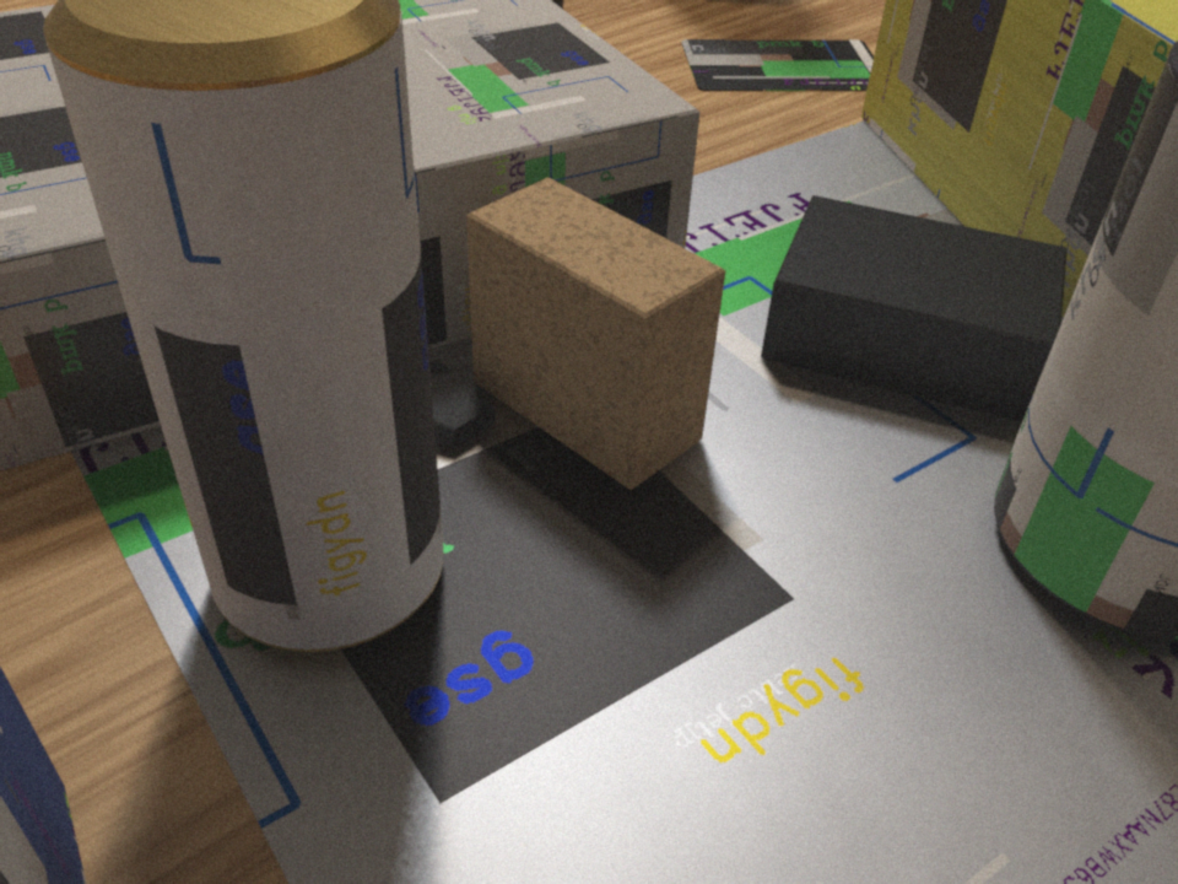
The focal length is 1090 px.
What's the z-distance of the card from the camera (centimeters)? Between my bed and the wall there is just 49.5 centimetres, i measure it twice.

48.2

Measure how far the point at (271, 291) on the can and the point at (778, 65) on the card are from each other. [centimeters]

36.6

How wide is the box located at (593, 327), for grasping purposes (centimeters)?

6.9

